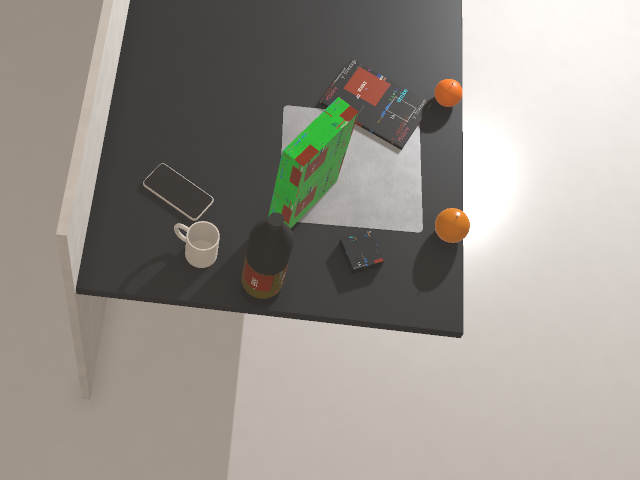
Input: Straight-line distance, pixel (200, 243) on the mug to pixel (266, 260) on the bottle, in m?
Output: Roughly 0.29 m.
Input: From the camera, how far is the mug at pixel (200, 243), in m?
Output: Estimated at 2.28 m.
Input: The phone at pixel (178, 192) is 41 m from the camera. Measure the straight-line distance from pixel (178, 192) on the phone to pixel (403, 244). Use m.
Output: 0.52 m
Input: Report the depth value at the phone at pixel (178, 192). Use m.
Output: It looks closer to 2.32 m, so I'd double-check that 41 m.
